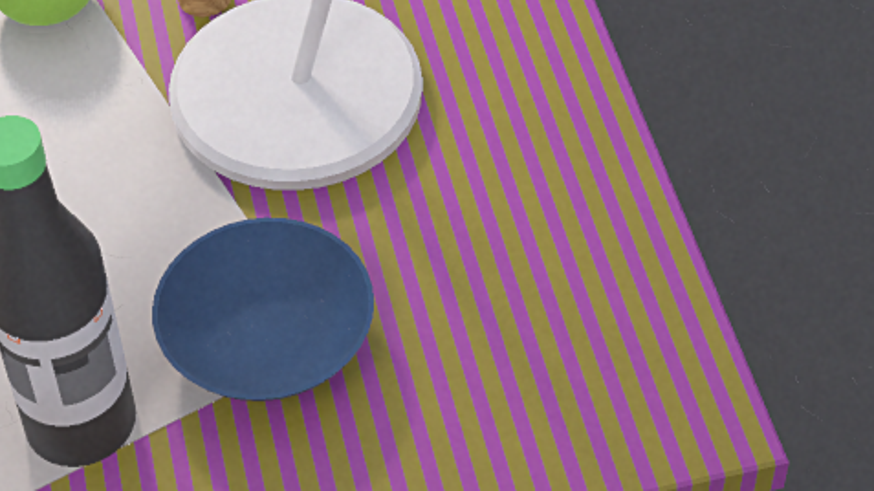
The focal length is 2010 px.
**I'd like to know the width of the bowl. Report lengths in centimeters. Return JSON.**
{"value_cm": 12}

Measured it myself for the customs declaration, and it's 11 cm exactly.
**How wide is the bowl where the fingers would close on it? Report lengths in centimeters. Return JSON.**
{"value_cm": 11}

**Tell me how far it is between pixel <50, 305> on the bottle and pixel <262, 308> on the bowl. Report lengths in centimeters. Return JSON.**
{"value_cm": 17}

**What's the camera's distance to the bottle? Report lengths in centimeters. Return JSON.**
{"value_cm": 88}

